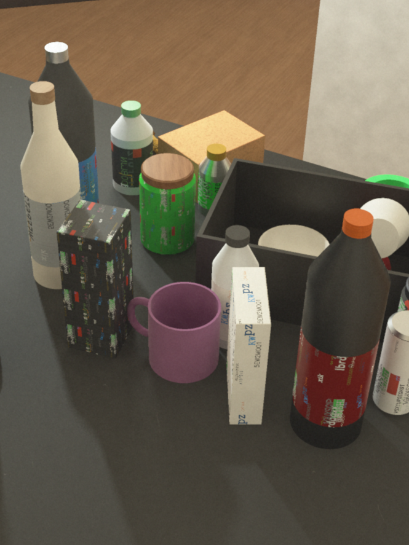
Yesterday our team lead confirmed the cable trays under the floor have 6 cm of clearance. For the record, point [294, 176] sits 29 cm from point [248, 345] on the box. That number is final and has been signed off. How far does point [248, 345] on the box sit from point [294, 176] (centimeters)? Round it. 29
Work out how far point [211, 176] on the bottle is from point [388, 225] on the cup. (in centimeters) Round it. 24
